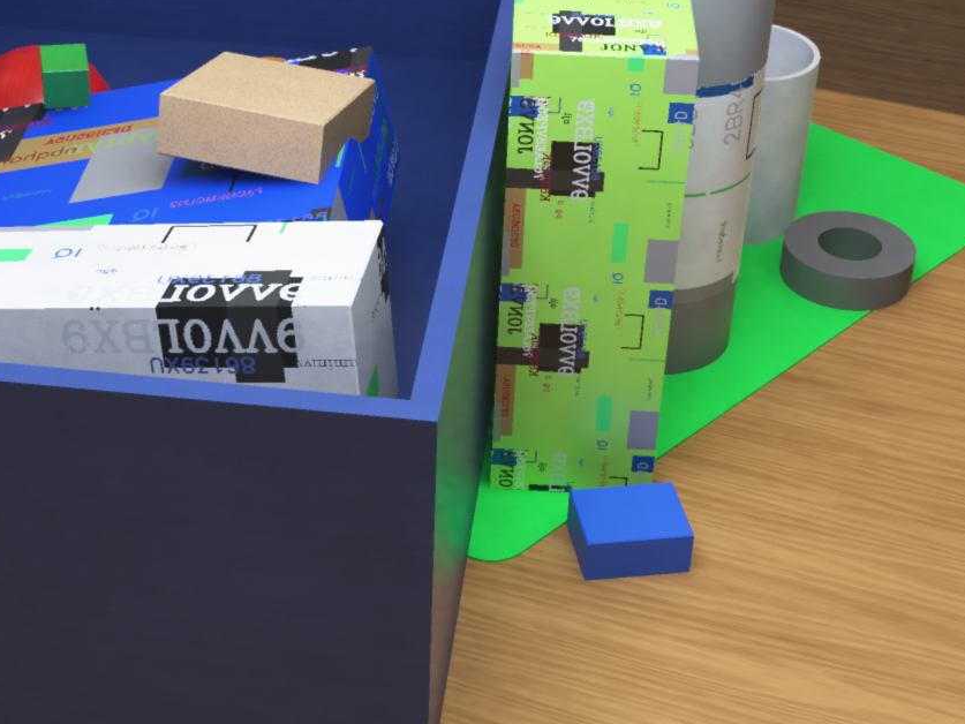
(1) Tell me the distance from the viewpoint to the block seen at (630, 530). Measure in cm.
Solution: about 76.1 centimeters
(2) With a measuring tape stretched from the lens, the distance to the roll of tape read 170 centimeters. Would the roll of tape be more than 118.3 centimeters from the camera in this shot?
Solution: yep
